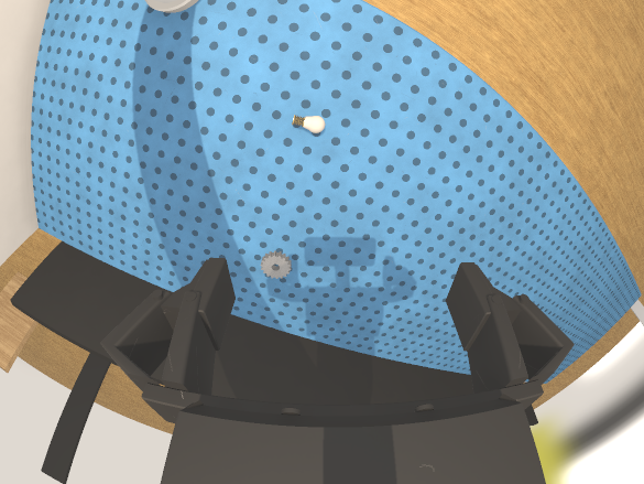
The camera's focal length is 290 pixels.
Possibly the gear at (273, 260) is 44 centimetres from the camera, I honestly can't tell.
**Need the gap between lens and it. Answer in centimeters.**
45.6 centimetres.

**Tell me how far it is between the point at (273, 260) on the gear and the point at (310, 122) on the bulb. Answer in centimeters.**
22.6 centimetres.

